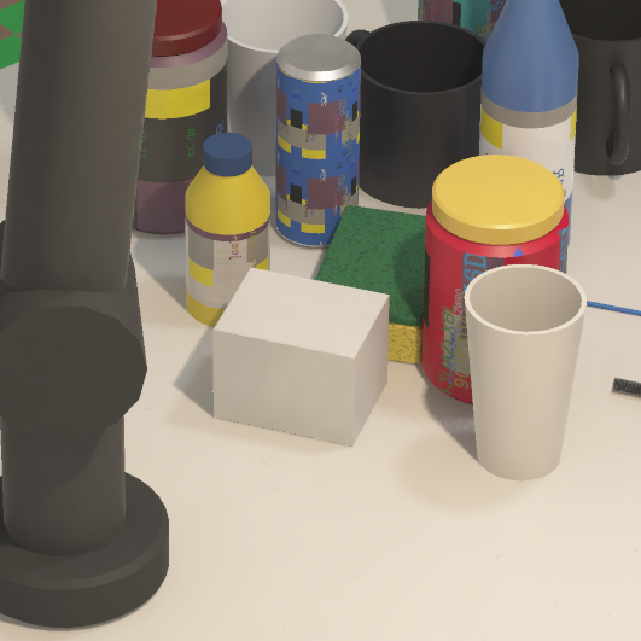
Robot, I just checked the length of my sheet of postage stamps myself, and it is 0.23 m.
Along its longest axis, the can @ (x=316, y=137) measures 0.14 m.
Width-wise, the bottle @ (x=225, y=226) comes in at 0.05 m.
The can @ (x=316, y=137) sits 2.82 m from the camera.
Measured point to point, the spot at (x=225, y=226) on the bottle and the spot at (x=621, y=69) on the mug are 0.3 m apart.
